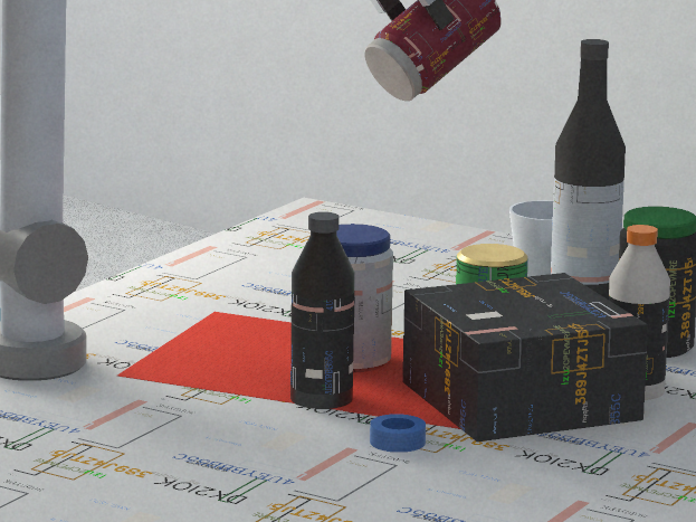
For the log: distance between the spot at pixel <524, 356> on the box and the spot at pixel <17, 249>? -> 1.7ft
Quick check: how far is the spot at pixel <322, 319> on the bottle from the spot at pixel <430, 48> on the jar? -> 1.3ft
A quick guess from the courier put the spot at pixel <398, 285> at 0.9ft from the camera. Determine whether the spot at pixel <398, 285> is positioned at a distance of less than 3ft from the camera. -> no
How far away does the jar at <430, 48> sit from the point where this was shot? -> 9.4ft
